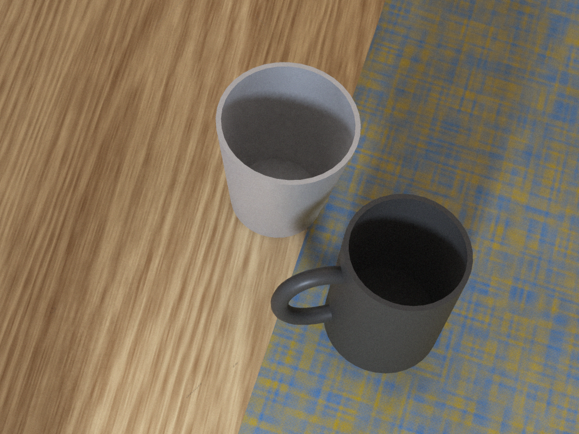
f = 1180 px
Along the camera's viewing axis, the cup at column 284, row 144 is 74 cm out.
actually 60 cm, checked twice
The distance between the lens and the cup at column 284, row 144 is 60 cm.
